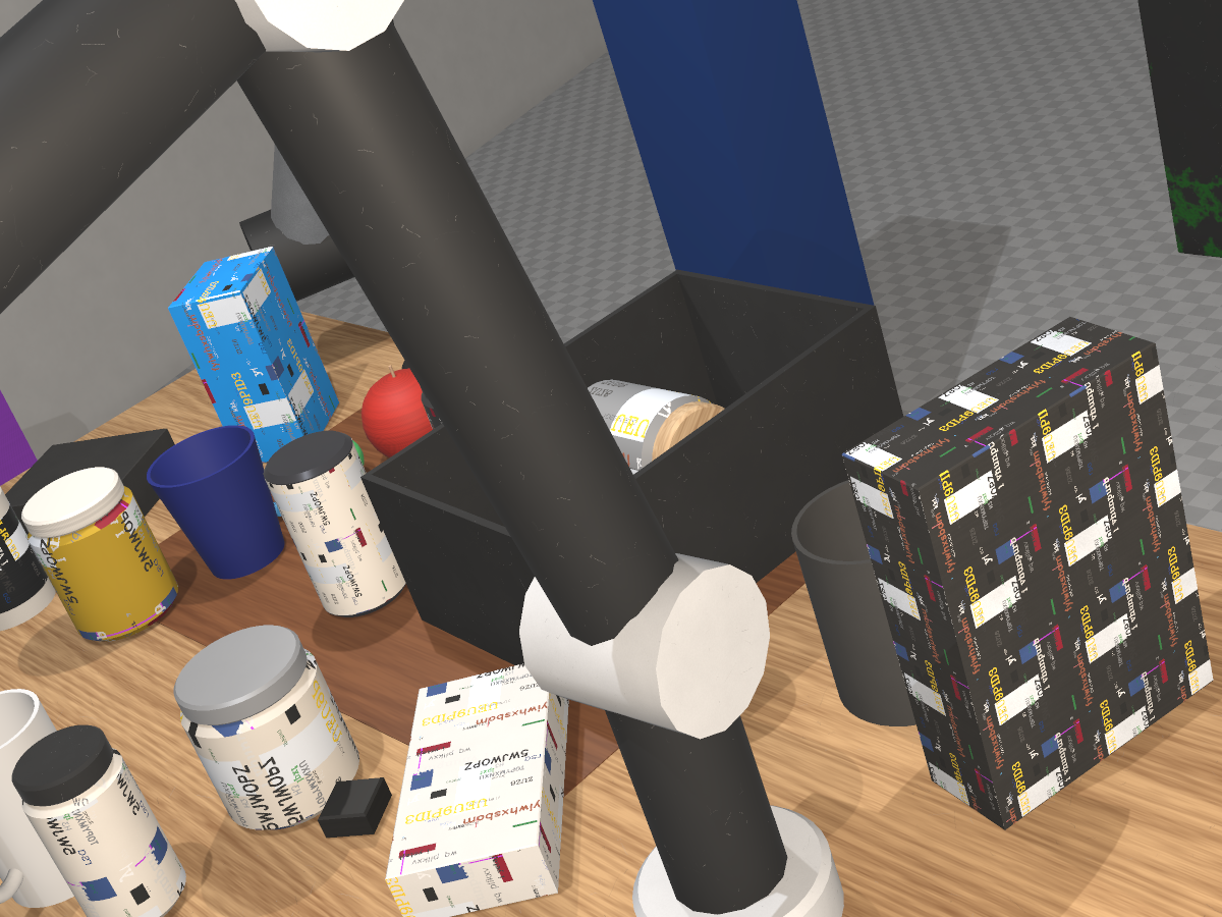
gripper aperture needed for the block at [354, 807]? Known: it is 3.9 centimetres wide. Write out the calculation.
Real size ≈ 3.9 cm (from the question)
So the width is 3.9 cm.
